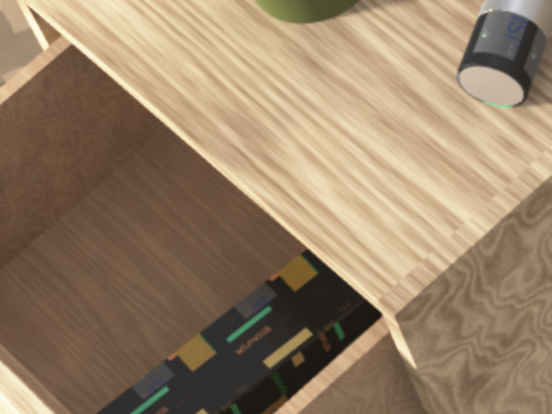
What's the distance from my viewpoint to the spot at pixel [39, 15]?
1.49 meters
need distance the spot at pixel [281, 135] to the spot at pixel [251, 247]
0.15 meters
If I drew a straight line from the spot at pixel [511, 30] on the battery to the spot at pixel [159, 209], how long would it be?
0.28 meters
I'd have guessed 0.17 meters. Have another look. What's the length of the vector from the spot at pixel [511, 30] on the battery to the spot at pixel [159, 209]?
0.28 meters
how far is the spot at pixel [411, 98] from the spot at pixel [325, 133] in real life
0.04 meters
